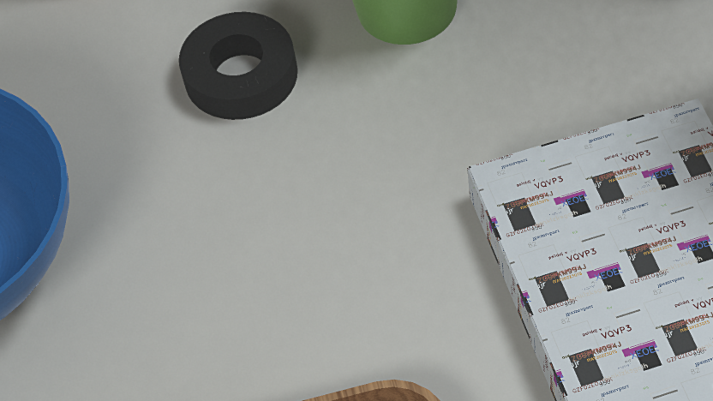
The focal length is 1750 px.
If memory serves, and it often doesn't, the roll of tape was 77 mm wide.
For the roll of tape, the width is 67 mm.
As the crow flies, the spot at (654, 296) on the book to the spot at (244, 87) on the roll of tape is 280 mm.
